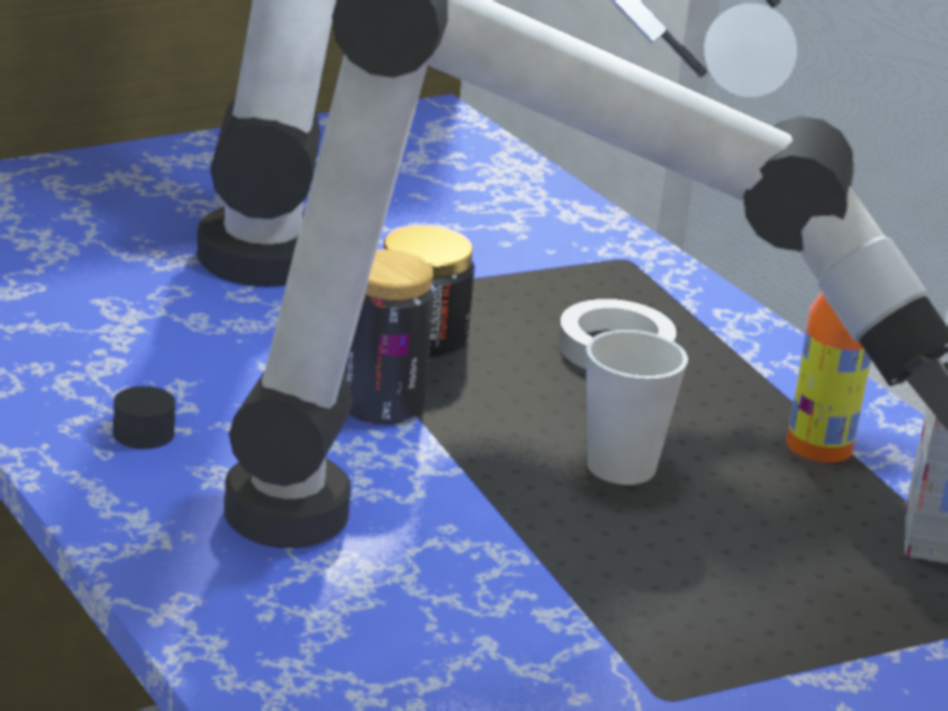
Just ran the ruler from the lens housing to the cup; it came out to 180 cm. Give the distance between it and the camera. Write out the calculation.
Depth = 180.0 cm (given)
There's nothing to calculate: the depth is 180.0 cm.
